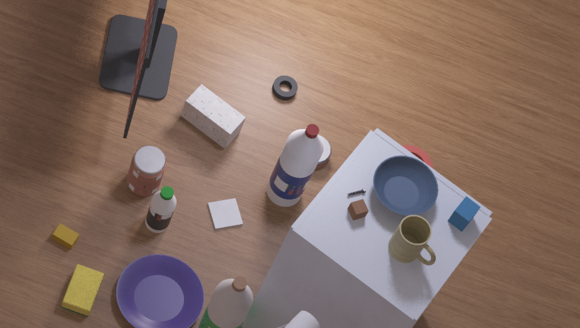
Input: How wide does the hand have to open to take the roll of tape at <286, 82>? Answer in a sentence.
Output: Edge to edge, the roll of tape at <286, 82> spans 0.06 meters.
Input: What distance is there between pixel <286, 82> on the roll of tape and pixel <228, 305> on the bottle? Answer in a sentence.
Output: The vector from pixel <286, 82> on the roll of tape to pixel <228, 305> on the bottle has a length of 0.78 meters.
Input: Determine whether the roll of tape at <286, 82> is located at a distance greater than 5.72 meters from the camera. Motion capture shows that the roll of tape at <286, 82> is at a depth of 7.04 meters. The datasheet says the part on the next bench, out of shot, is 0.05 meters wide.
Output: Yes.
